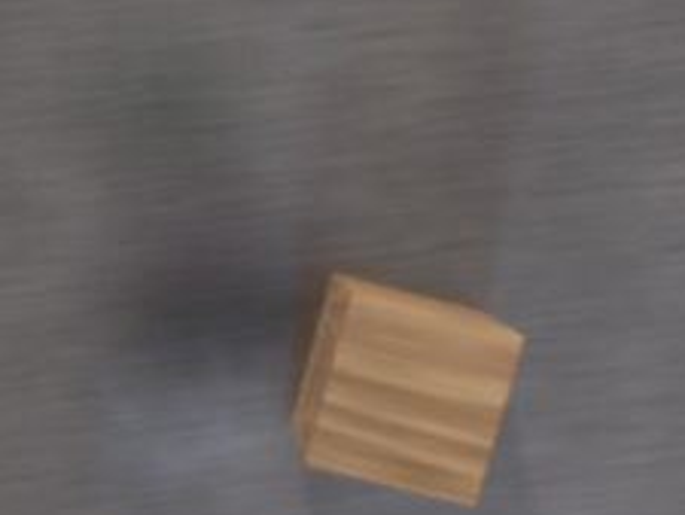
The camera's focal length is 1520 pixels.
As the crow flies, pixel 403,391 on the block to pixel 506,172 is 62 millimeters.
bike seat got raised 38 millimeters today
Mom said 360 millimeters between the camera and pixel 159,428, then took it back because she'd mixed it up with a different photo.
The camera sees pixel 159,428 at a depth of 330 millimeters.
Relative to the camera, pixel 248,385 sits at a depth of 331 millimeters.
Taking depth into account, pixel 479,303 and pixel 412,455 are 48 millimeters apart.
